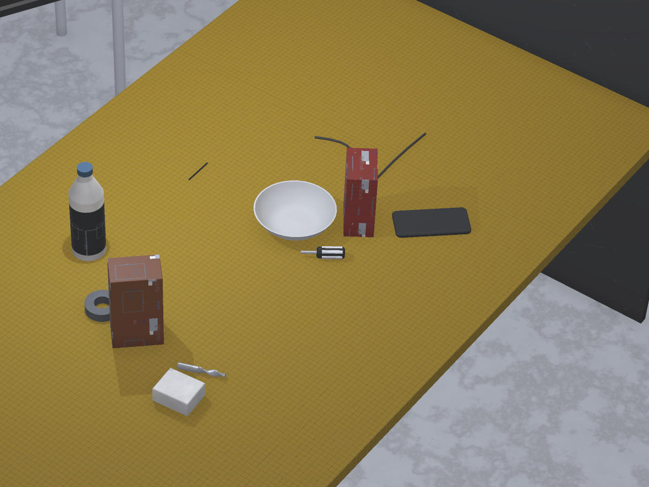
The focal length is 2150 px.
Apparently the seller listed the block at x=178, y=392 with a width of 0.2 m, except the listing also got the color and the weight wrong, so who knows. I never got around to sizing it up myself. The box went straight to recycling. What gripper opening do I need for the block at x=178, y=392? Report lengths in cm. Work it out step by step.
Depth ≈ 393.9 cm
Edge pixels: (158, 382), (199, 401)
Apparent span = sqrt((199 - 158)^2 + (401 - 382)^2) = 45 px
Actual span = depth * apparent span / focal length = 393.9 * 45 / 2150 = 8.2 cm
